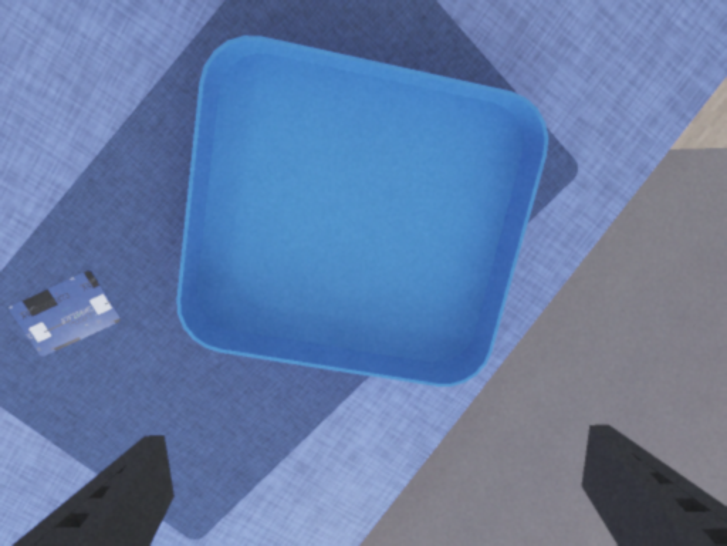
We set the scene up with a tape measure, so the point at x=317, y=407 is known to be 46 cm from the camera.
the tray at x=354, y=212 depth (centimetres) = 41
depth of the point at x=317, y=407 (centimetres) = 46
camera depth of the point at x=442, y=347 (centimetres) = 45
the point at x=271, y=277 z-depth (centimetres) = 42
